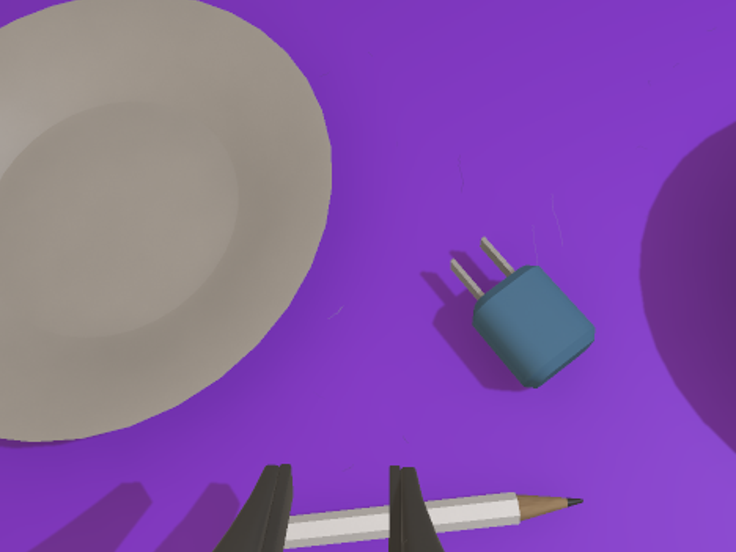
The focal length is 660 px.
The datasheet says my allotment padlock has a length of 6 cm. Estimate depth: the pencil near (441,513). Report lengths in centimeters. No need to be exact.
19 cm
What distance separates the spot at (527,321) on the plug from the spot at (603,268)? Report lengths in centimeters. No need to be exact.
5 cm
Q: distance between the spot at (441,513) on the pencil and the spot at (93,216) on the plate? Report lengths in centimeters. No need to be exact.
16 cm
